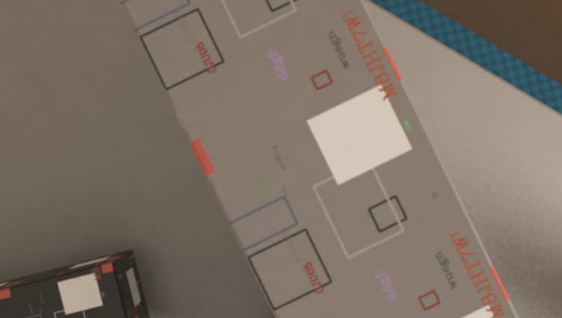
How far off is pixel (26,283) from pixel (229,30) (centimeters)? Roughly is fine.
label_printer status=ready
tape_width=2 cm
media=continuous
The straight-line distance between pixel (229,30) and pixel (26,283) is 30 cm.
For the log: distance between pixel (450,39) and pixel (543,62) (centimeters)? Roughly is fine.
The vector from pixel (450,39) to pixel (543,62) has a length of 17 cm.
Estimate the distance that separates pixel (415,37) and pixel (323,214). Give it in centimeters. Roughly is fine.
Pixel (415,37) and pixel (323,214) are 33 cm apart.
